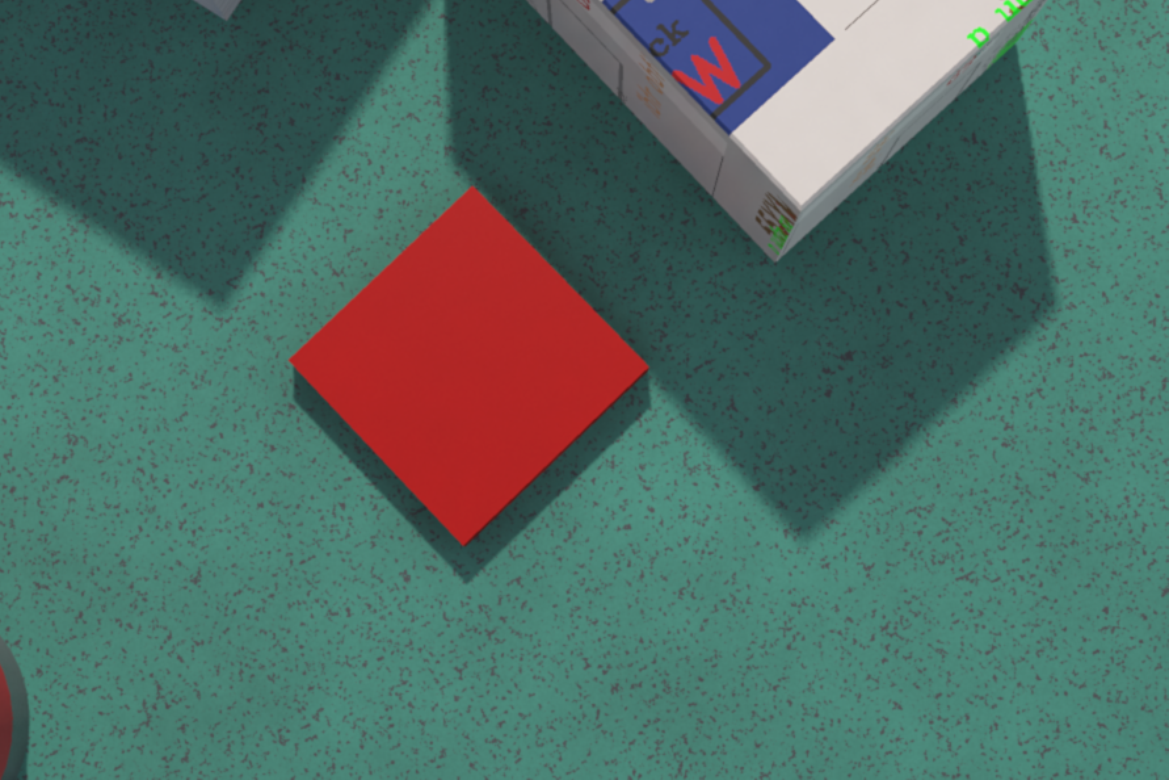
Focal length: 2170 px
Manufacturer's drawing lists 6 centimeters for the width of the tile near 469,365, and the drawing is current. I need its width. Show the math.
True span = 6.0 cm (from the question)
There's nothing to calculate: the width is 6.0 cm.
